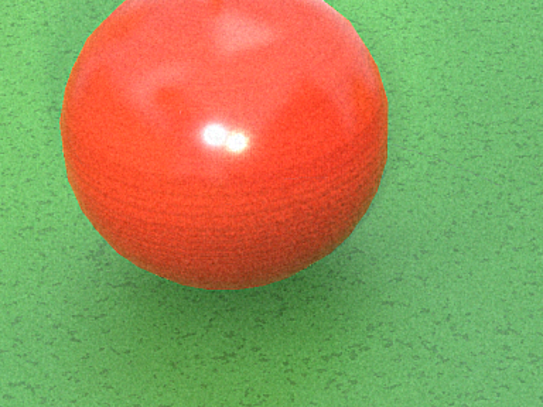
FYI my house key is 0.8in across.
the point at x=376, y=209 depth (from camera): 12.8in.
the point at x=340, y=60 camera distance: 11.1in.
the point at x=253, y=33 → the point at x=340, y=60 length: 0.6in.
